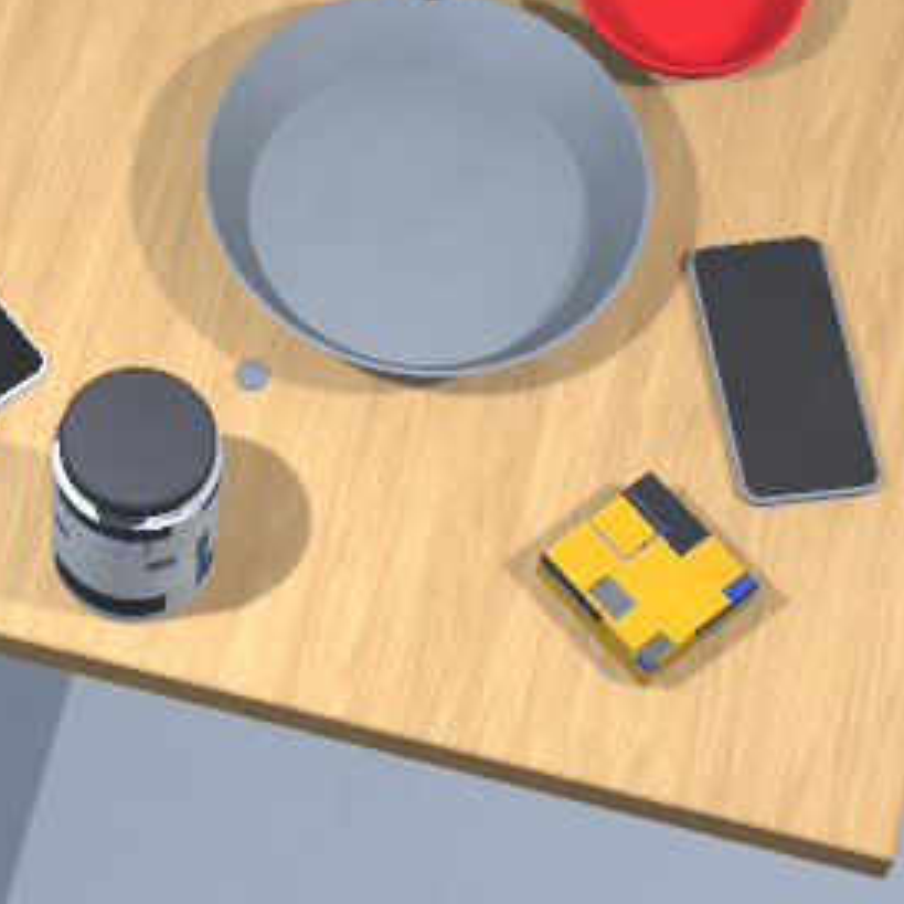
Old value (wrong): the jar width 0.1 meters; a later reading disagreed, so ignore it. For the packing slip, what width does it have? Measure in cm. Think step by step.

Depth ~ 199.4 cm
Opposite edges: (55, 489), (217, 496)
Apparent size = sqrt((217 - 55)**2 + (496 - 489)**2) = 162 px
Focal length ~ 4060 px
Actual size = depth * apparent size / focal length = 199.4 * 162 / 4060 = 8.0 cm
